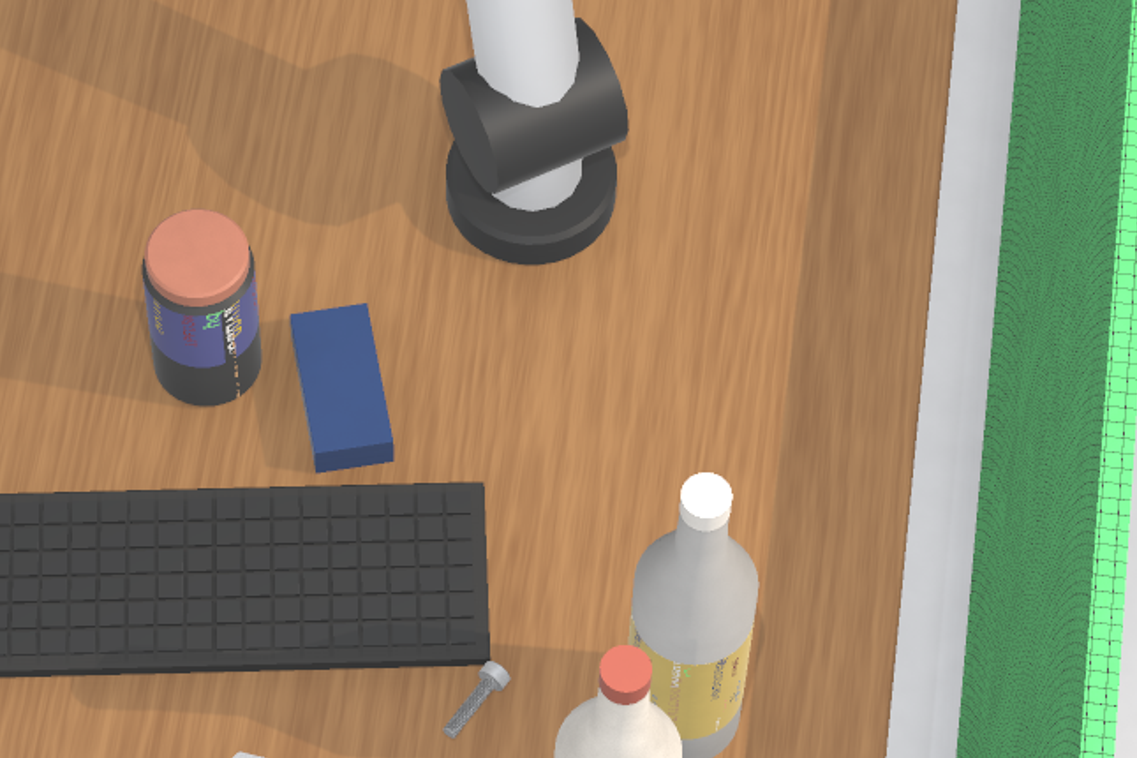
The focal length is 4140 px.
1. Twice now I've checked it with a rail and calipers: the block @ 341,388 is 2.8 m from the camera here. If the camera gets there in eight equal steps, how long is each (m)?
That would be 0.35 m.
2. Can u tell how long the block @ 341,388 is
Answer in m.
It's 0.11 m long.
